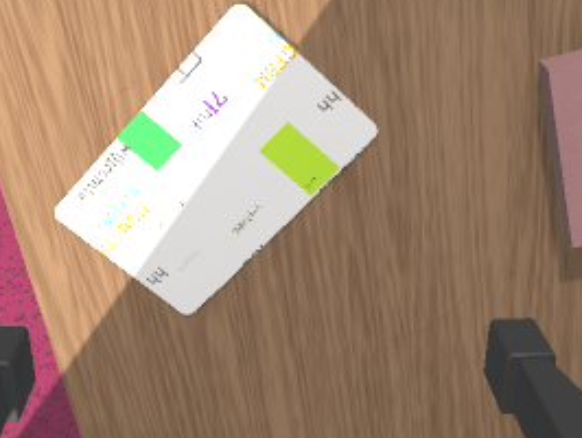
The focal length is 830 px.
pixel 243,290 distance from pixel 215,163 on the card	0.044 m
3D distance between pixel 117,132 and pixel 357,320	0.095 m
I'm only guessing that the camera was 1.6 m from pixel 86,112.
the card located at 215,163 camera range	0.24 m
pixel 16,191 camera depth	0.245 m
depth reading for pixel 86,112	0.234 m
